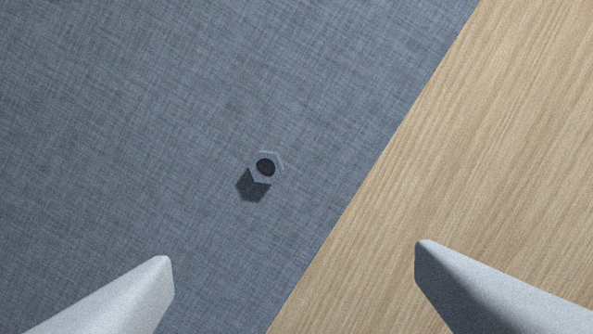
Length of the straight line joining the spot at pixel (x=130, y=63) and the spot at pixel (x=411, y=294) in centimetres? About 24 cm.
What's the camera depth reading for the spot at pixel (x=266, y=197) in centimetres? About 23 cm.
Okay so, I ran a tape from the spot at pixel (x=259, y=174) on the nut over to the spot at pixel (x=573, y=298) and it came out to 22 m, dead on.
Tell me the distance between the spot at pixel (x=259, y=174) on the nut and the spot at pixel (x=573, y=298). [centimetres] Roughly 22 cm. The 22 m figure must have the wrong number or unit.
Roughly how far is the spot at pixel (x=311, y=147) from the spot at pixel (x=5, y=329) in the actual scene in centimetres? About 27 cm.
